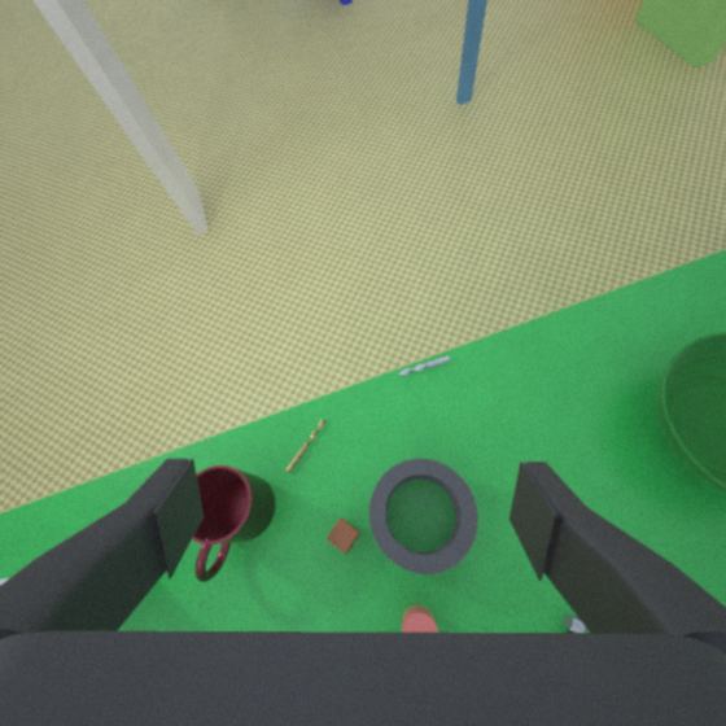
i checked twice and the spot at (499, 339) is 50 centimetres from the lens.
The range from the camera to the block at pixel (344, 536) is 40 centimetres.
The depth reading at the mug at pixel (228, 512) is 44 centimetres.
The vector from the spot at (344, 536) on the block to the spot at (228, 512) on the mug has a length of 14 centimetres.
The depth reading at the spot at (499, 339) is 50 centimetres.
